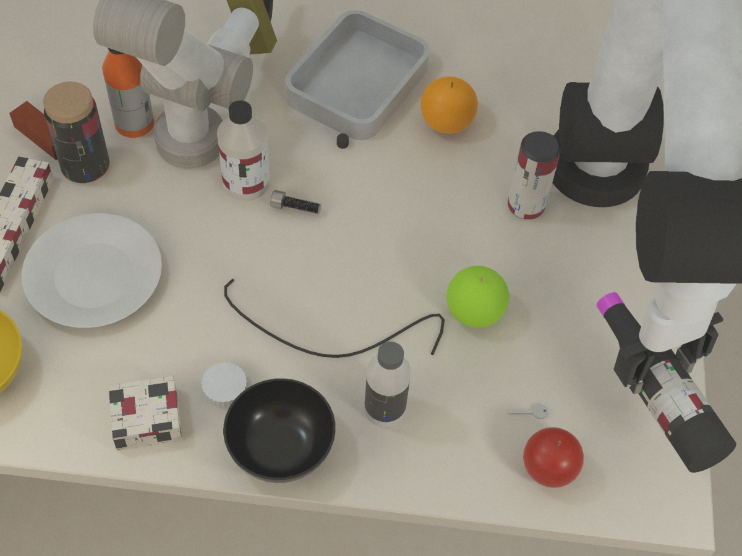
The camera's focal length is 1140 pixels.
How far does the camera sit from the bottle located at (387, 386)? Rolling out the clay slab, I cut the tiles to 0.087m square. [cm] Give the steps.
Physical size ≈ 5.1 cm
Edges: (366, 381), (409, 387)
Size in pixels = sqrt((409 - 366)^2 + (387 - 381)^2) = 43 px
Depth = focal length * physical size / size in pixels = 1140 * 5.1 / 43 = 135.2 cm
